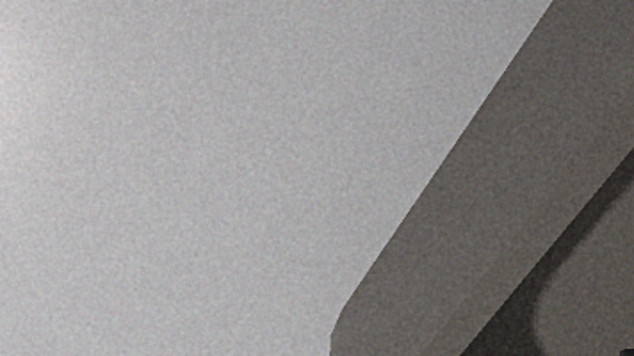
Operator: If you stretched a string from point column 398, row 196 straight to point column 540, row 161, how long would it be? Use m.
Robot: 0.062
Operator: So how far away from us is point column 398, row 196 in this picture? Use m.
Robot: 0.199
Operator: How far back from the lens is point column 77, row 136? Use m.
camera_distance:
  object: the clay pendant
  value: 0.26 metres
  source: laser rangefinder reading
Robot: 0.194
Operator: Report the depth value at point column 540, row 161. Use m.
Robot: 0.142
